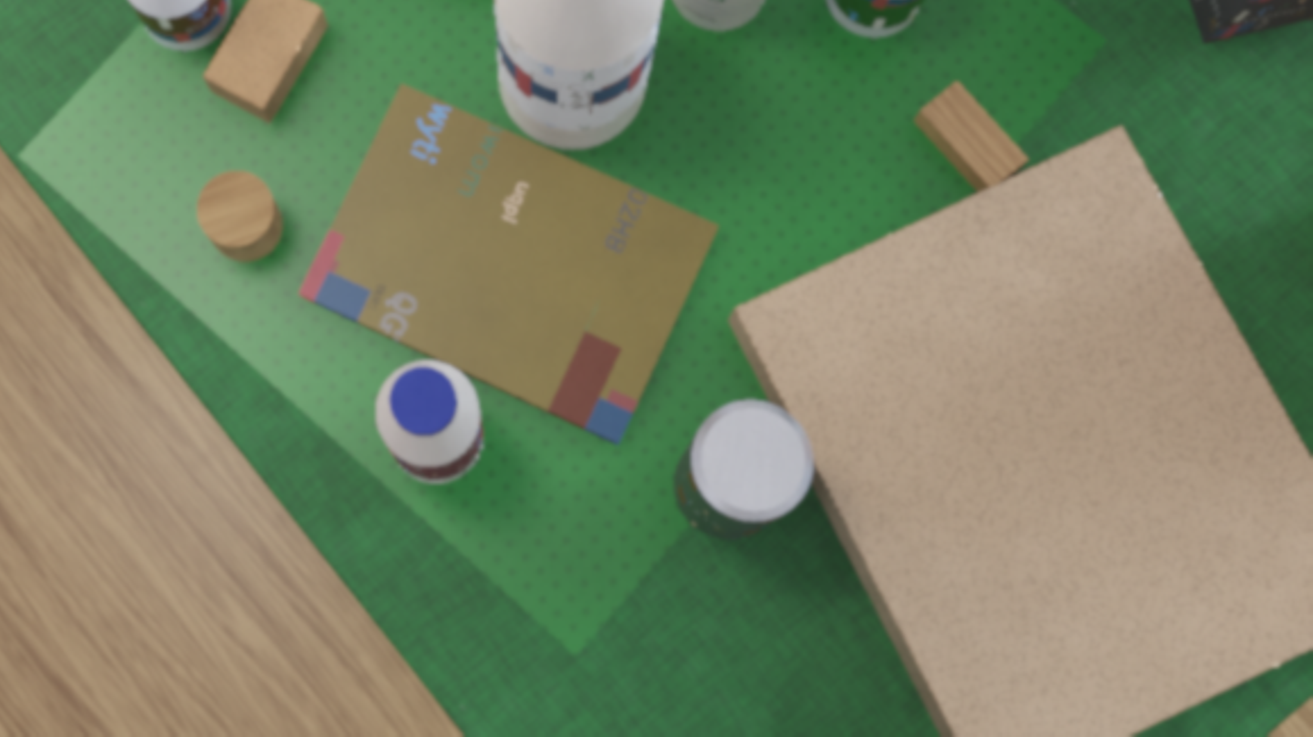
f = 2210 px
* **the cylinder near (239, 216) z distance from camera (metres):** 1.107
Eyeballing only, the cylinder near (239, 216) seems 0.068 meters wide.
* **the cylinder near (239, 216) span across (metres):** 0.036
